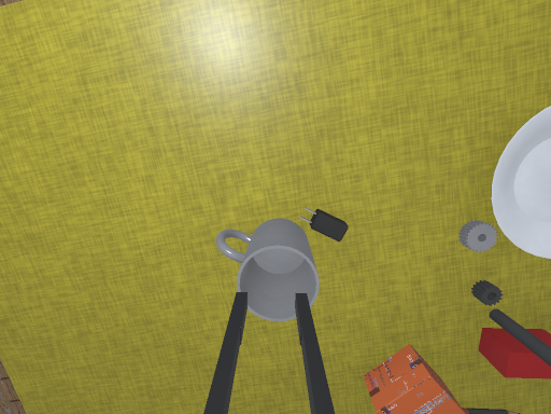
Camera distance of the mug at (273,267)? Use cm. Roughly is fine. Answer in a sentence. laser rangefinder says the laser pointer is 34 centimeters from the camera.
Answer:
The camera sees the mug at (273,267) at a depth of 36 centimeters.
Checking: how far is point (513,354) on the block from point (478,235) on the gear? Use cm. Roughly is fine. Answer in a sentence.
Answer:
The straight-line distance between point (513,354) on the block and point (478,235) on the gear is 15 centimeters.
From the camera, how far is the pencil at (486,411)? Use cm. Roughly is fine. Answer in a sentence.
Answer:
The camera sees the pencil at (486,411) at a depth of 39 centimeters.
